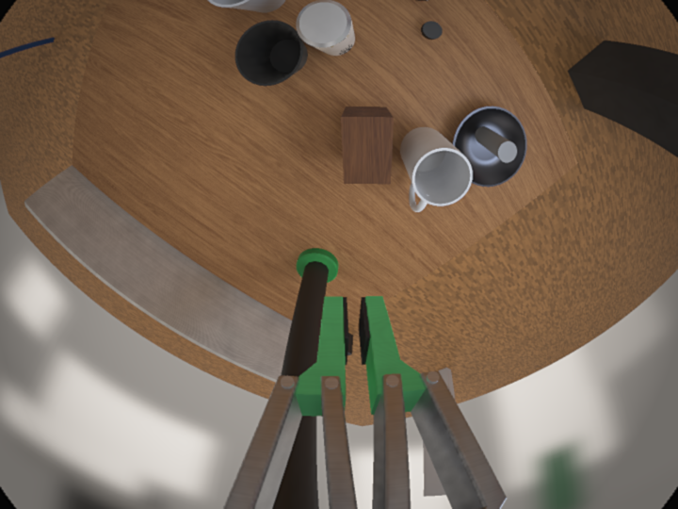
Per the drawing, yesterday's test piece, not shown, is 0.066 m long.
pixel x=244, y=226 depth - 0.5 m.
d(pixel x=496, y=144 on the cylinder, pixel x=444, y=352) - 2.664 m.
